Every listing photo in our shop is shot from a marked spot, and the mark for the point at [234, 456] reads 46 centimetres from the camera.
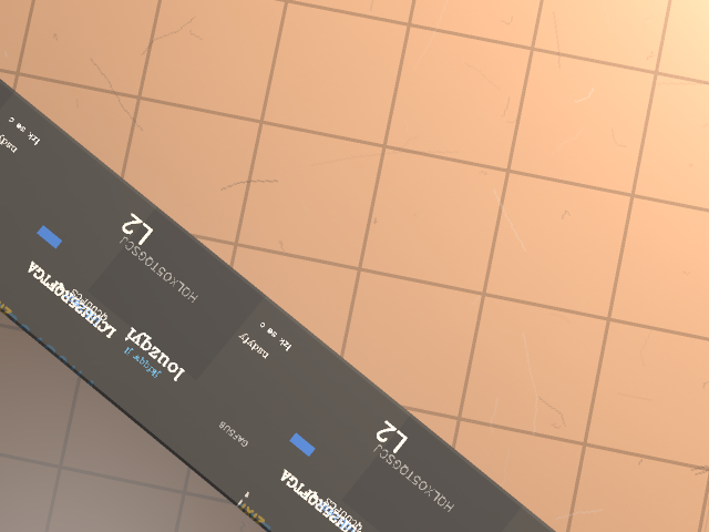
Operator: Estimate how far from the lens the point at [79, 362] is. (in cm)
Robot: ~46.2 centimetres
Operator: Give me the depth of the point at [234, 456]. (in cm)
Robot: 46 centimetres
